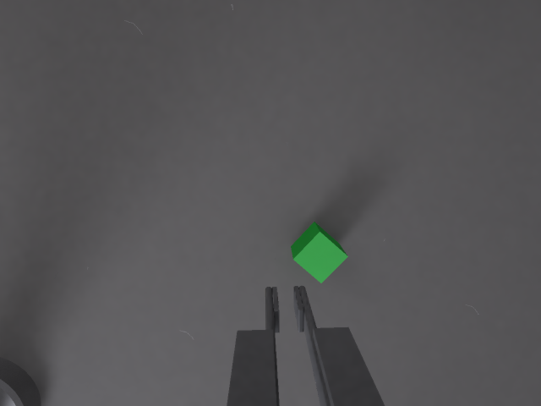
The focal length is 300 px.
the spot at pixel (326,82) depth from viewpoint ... 225 millimeters
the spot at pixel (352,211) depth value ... 245 millimeters
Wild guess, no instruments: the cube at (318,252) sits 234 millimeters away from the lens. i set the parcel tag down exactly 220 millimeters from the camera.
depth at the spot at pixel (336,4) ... 215 millimeters
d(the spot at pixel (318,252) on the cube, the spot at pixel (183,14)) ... 198 millimeters
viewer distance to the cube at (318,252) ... 221 millimeters
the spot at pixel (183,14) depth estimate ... 217 millimeters
